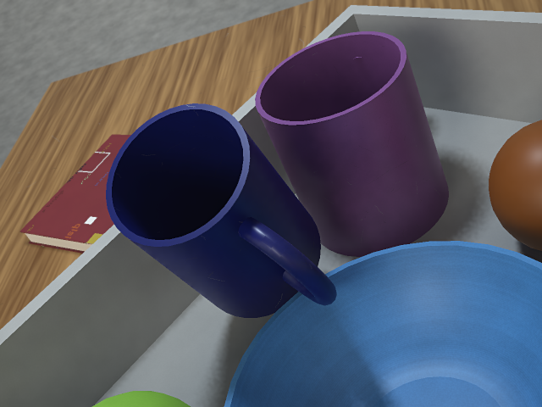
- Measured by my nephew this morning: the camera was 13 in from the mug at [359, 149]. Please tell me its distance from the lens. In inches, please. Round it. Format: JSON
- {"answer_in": 13}
